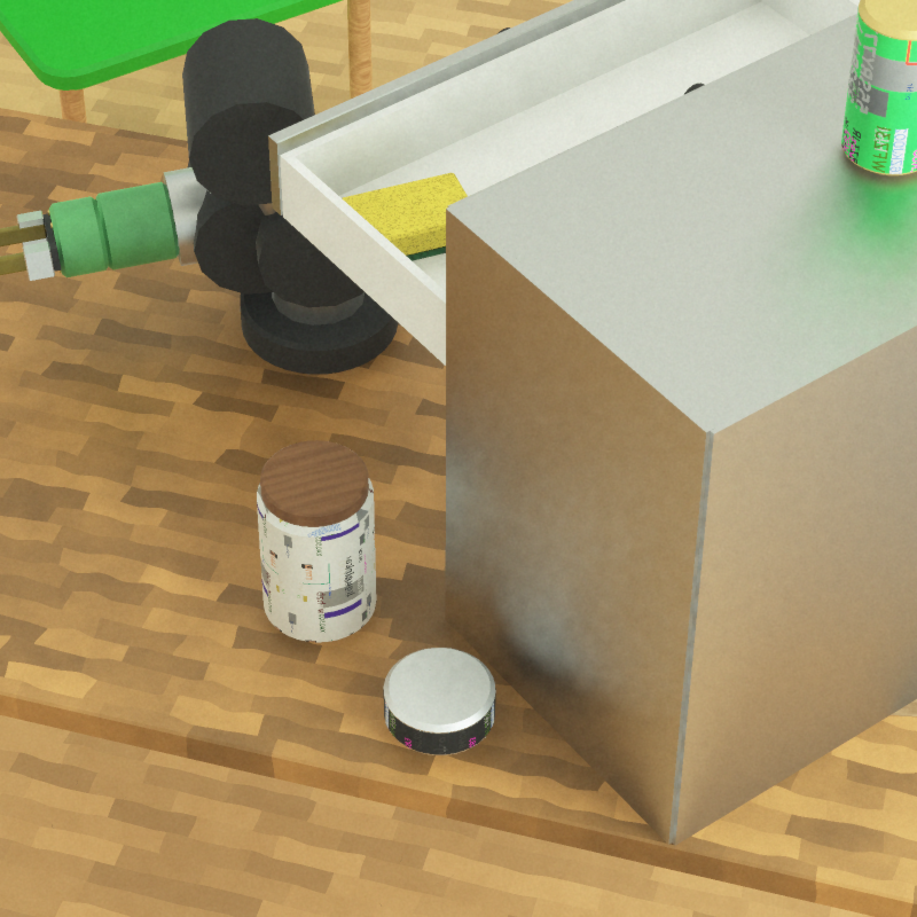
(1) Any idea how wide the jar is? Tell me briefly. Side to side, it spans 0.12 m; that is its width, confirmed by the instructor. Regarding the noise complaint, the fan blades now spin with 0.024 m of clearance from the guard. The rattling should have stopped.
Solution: 0.12 m
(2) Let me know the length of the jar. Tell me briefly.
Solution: It's 0.22 m long.
